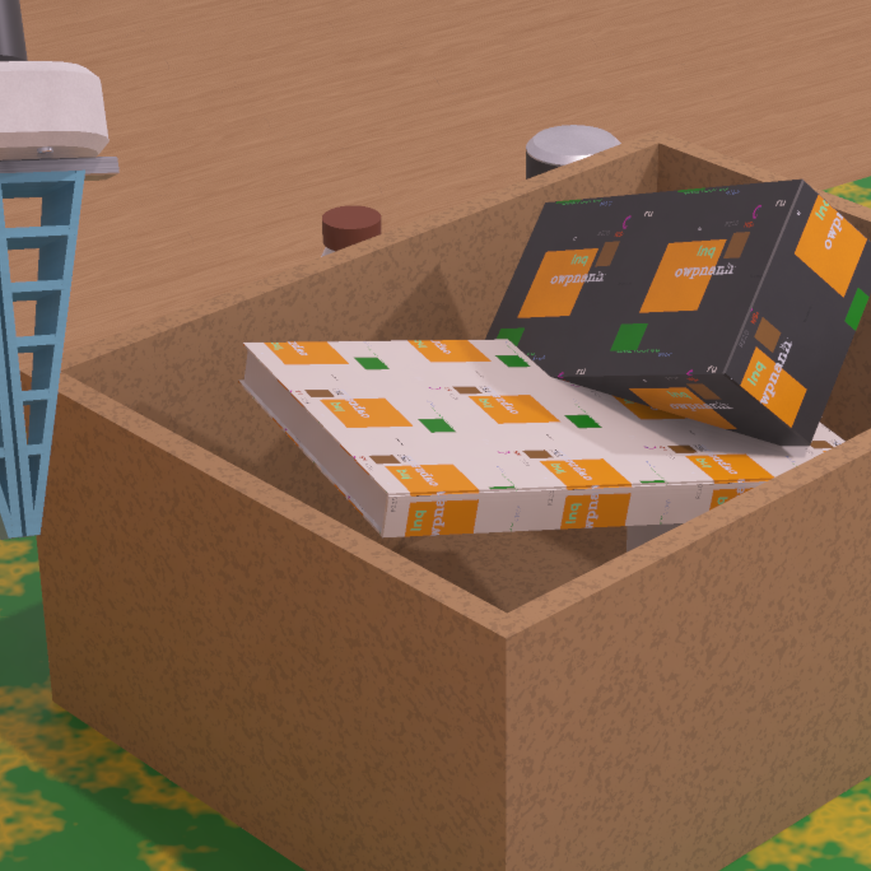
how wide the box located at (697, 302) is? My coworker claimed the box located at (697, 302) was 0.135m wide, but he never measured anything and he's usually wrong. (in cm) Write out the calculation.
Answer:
Distance from the camera ≈ 119.7 cm
Endpoints: (652, 406), (718, 187)
Size in pixels = √((718 − 652)² + (406 − 187)²) = 229 px
Focal length ≈ 2720 px
Actual size = distance from the camera × size in pixels ÷ focal length = 119.7 × 229 ÷ 2720 = 10.1 cm
